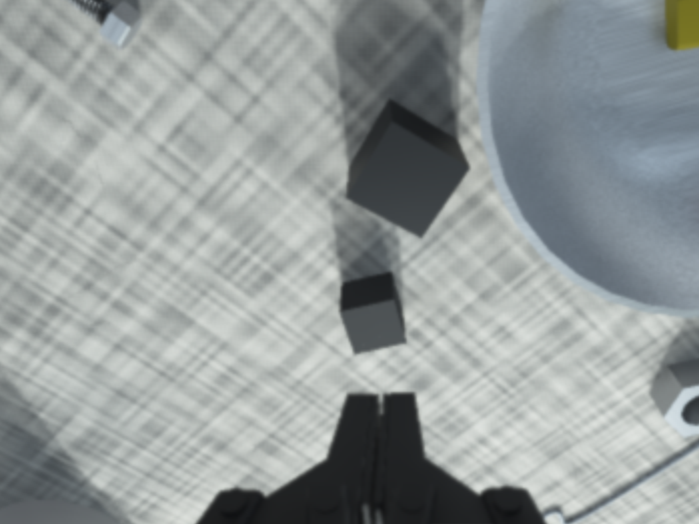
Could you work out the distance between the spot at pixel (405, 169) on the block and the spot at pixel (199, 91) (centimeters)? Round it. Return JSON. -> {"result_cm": 8}
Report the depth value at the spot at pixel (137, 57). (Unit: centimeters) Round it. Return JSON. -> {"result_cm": 20}
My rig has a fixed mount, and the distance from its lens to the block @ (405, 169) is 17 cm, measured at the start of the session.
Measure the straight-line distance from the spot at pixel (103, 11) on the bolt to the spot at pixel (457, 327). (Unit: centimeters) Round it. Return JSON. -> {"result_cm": 16}
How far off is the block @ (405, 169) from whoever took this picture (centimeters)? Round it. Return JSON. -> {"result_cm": 17}
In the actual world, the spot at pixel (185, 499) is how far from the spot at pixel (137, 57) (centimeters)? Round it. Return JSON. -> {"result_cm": 21}
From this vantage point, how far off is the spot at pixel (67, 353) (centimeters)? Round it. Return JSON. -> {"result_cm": 24}
